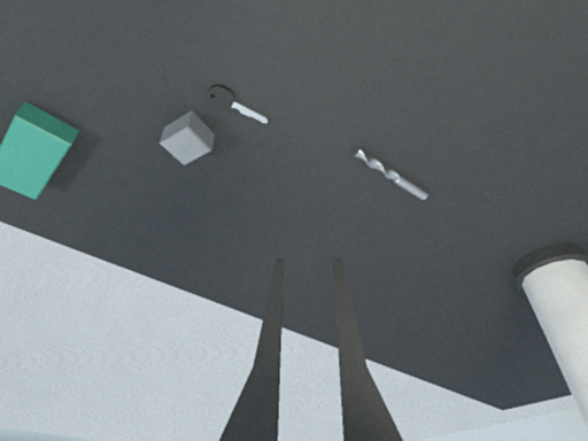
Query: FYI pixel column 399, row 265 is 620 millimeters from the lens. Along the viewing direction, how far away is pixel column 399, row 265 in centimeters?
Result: 62
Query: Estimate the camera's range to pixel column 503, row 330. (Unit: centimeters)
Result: 82.3
